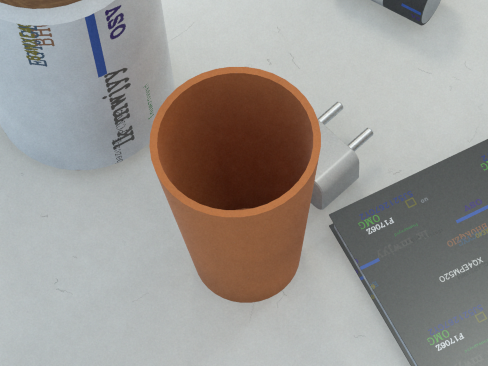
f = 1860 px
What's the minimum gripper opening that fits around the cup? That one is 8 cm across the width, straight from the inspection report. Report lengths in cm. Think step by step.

Physical span = 8.0 cm (as stated)
Answer: 8.0 cm
